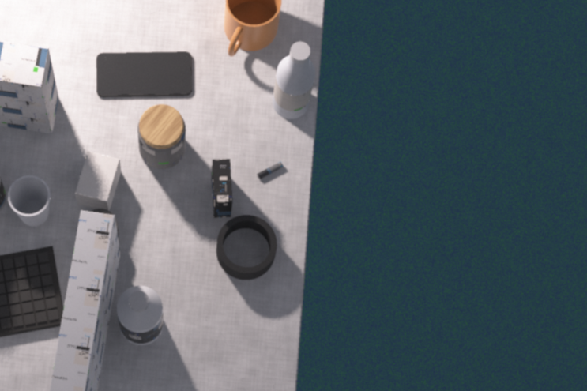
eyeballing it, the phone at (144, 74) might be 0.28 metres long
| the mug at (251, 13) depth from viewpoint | 2.8 metres |
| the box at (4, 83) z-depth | 2.55 metres |
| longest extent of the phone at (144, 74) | 0.16 metres |
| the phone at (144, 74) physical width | 0.07 metres |
